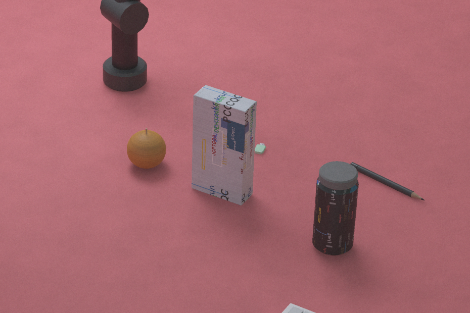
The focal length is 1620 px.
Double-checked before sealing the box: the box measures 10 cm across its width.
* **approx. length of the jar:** 15 cm.
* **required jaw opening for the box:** 10 cm.
